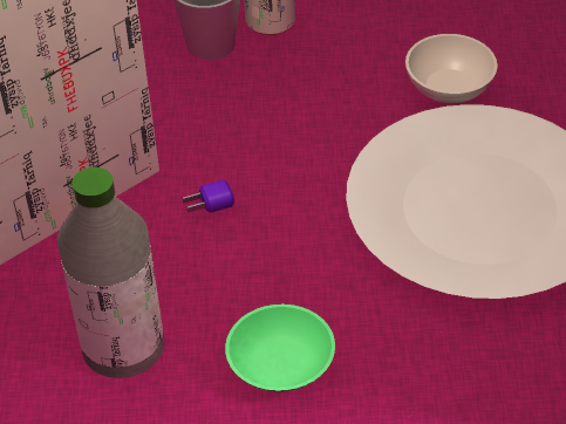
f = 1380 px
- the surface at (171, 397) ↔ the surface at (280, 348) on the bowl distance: 10cm
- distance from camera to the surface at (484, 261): 122.8cm
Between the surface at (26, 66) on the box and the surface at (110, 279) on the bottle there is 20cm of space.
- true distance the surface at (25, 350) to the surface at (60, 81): 23.1cm
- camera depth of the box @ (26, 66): 115.4cm
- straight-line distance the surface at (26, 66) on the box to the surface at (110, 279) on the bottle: 20cm
